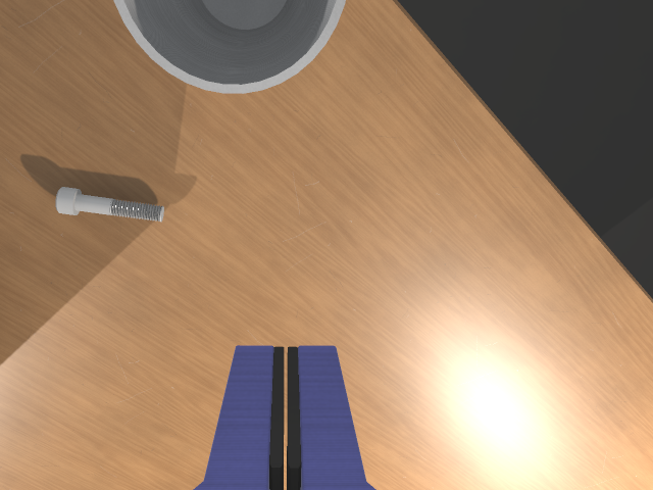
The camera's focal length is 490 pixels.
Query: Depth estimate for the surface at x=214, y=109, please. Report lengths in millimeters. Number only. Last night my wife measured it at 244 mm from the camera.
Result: 244
